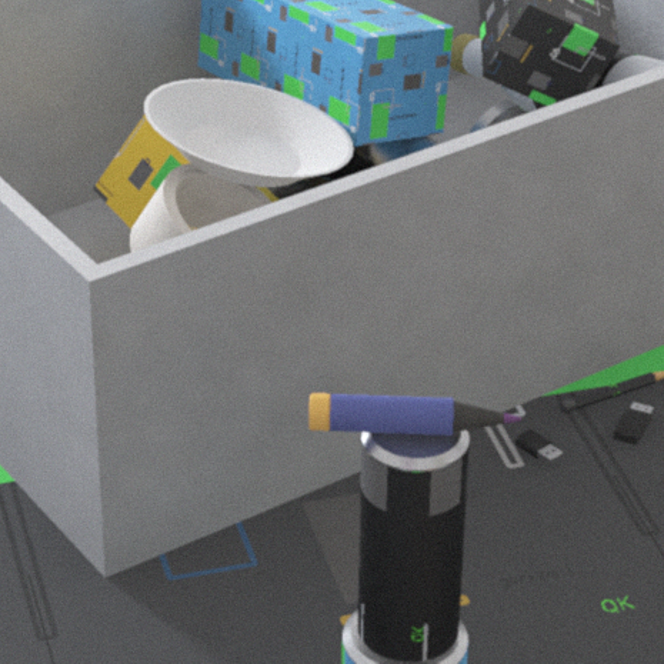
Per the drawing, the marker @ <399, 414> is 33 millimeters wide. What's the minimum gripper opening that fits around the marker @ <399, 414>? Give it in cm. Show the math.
Actual size ≈ 3.3 cm, as given
So the width is 3.3 cm.
